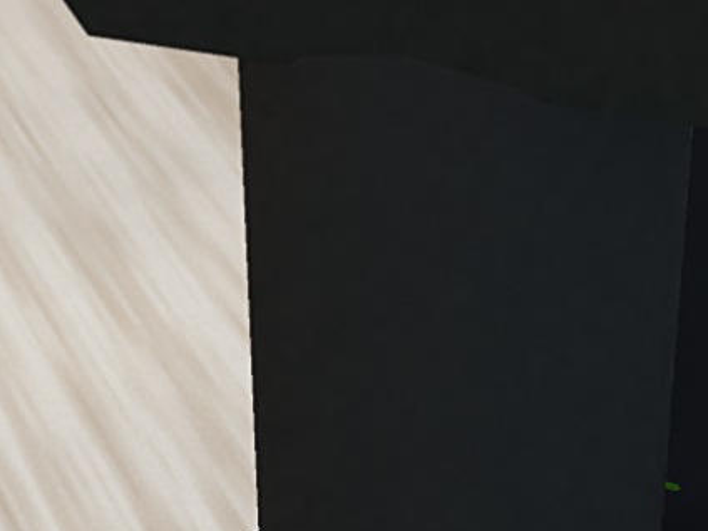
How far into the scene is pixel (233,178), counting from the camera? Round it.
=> About 0.43 m
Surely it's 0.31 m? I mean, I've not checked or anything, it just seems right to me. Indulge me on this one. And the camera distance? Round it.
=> About 0.43 m
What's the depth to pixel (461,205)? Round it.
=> About 0.21 m
